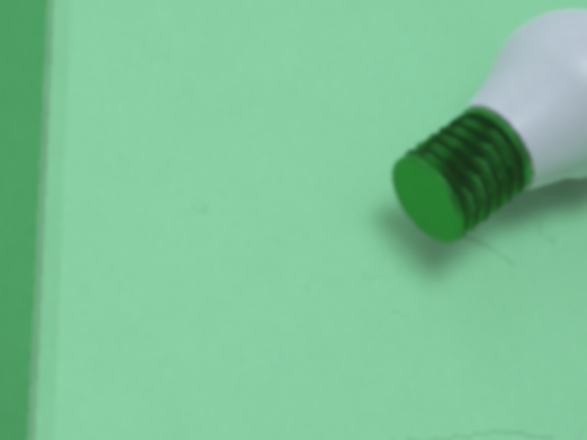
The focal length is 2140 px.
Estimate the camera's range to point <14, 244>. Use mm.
1193 mm.
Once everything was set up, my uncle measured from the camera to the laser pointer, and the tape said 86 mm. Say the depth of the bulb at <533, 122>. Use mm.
246 mm.
